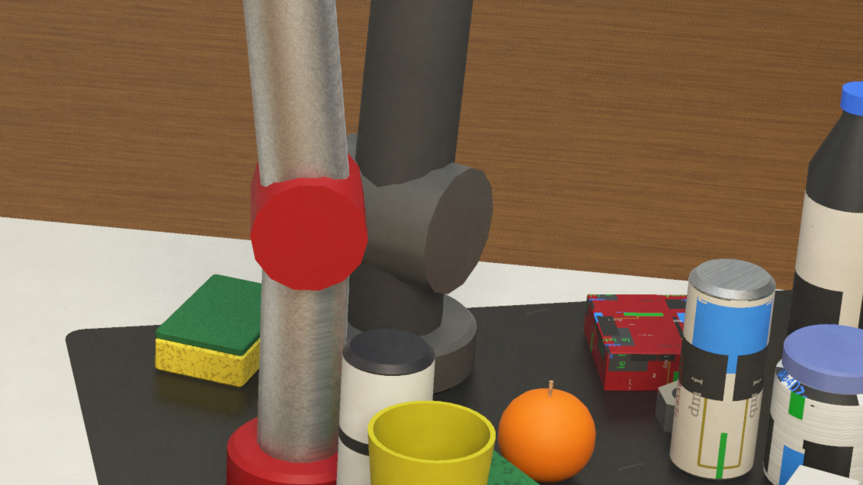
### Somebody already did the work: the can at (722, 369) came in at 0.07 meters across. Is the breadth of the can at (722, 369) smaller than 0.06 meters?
No.

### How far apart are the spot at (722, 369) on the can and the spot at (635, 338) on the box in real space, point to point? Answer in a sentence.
A straight line from the spot at (722, 369) on the can to the spot at (635, 338) on the box would be 0.21 meters long.

